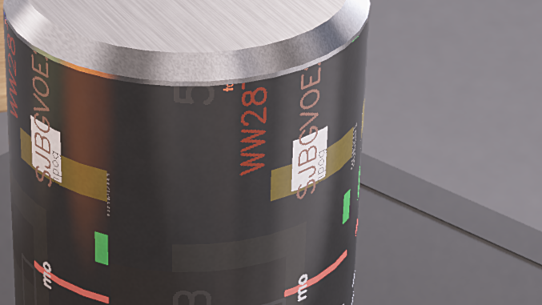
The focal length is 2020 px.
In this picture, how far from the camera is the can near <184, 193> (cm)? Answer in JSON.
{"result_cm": 38.8}
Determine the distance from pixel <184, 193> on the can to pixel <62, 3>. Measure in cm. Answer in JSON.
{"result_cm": 4.5}
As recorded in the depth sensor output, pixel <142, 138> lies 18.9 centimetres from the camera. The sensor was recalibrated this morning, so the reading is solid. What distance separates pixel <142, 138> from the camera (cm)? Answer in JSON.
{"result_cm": 18.9}
